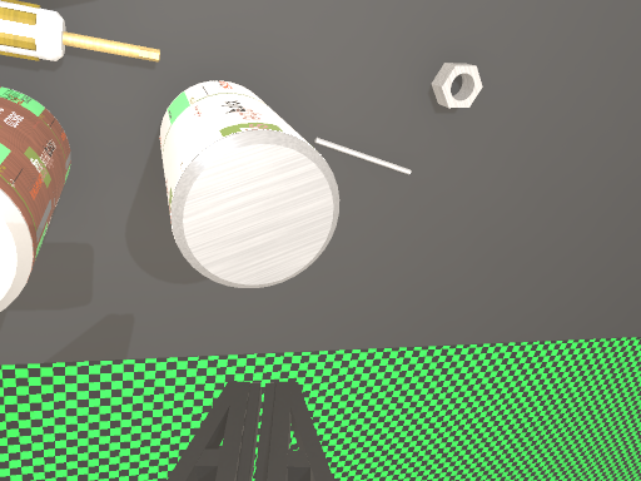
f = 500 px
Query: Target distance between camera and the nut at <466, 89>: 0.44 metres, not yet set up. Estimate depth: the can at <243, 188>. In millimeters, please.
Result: 183 mm
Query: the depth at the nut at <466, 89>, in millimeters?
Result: 324 mm
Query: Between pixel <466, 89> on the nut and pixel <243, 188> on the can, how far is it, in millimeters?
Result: 203 mm
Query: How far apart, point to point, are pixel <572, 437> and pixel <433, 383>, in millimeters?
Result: 737 mm
